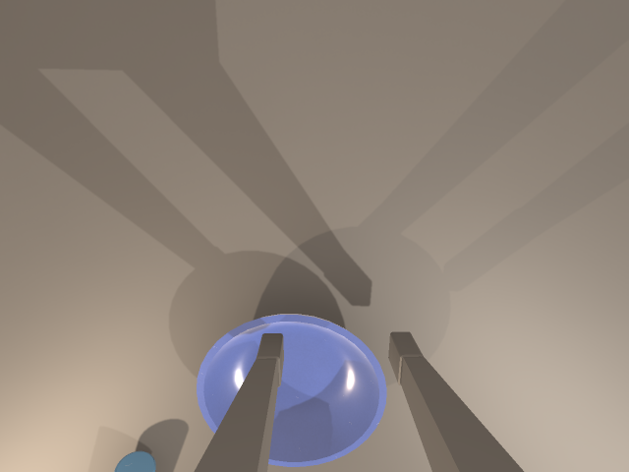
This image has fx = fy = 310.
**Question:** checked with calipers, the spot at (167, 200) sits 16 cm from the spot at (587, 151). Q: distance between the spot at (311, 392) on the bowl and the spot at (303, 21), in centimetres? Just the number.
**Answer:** 15.1

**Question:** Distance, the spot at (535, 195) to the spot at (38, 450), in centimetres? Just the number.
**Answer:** 26.8

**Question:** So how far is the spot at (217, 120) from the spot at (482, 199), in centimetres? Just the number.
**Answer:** 10.4

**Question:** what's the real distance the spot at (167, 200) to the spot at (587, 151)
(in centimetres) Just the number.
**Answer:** 16

